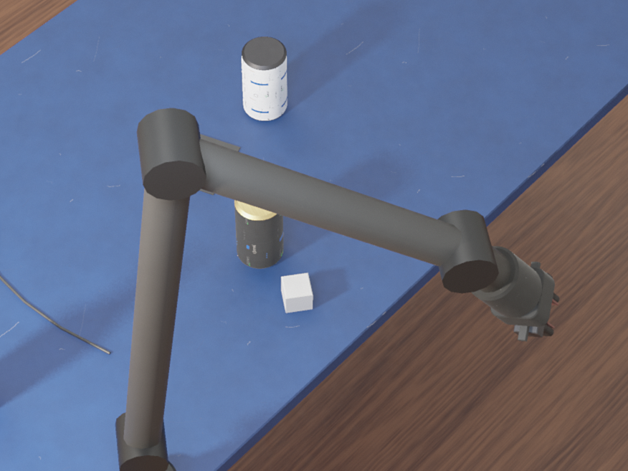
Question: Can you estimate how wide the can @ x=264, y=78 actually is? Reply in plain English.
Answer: It measures about 0.06 m.

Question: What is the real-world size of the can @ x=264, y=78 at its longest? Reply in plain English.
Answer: My estimate is 0.13 m.

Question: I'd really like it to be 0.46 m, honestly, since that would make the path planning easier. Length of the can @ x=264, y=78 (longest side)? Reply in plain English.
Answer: That's around 0.13 m.

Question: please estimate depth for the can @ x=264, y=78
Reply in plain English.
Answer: The camera is 2.32 m from the can @ x=264, y=78.

